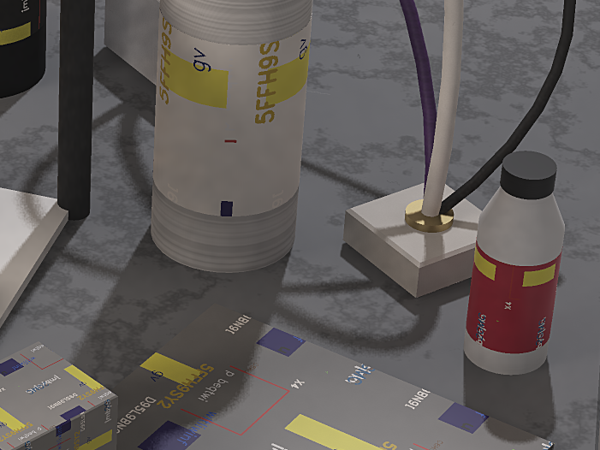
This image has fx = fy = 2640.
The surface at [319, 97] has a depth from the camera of 1.75 meters.
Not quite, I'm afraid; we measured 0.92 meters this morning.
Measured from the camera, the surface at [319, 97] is 0.92 meters away.
